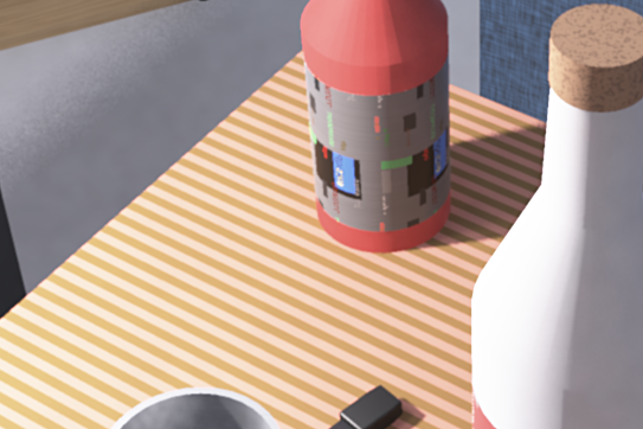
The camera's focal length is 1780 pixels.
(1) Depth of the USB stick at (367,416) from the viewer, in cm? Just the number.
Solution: 79.5
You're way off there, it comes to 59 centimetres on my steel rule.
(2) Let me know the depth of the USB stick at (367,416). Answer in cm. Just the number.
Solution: 59
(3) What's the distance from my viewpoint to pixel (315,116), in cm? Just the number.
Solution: 62.7
